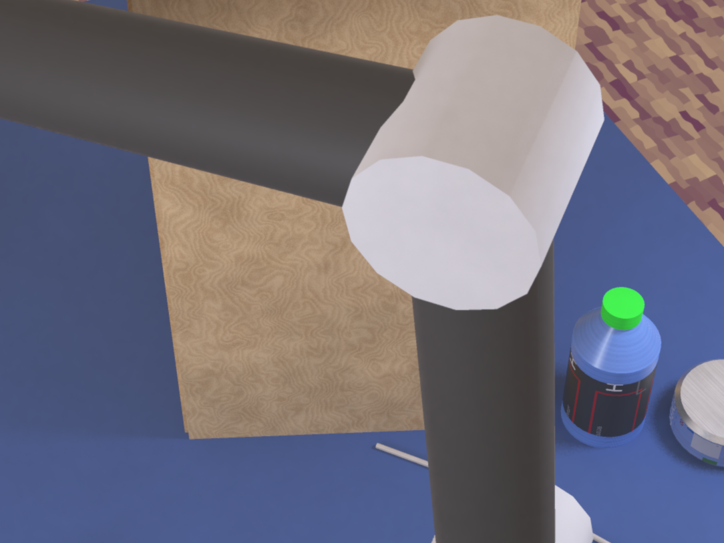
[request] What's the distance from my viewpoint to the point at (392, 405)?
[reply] The distance from the camera to the point at (392, 405) is 122.2 cm.
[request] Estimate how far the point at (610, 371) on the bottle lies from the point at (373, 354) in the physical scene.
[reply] The direct distance between the point at (610, 371) on the bottle and the point at (373, 354) works out to 17.4 cm.
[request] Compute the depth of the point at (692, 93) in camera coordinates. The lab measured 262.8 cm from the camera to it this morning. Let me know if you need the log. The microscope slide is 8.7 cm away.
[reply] Measured from the camera, the point at (692, 93) is 262.8 cm away.
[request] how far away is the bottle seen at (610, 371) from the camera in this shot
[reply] Seen from the camera, the bottle seen at (610, 371) lies at a depth of 116.8 cm.
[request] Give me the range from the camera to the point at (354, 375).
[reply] Seen from the camera, the point at (354, 375) lies at a depth of 119.2 cm.
